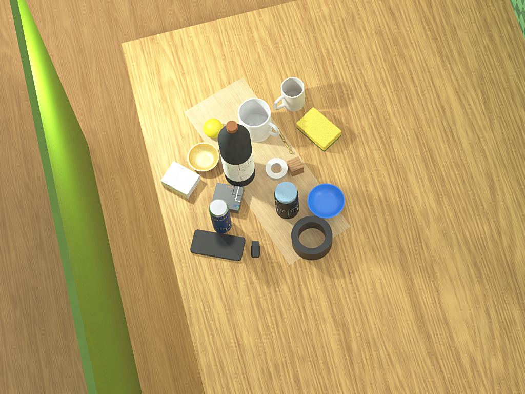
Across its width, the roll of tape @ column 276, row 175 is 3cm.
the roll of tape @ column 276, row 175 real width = 3cm
